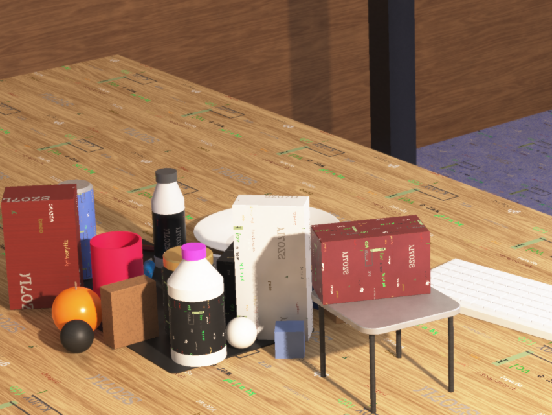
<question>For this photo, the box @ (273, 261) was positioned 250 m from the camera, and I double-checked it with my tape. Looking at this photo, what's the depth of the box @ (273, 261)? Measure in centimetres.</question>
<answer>About 253 cm, going by the photo. Is 250 m a typo?</answer>
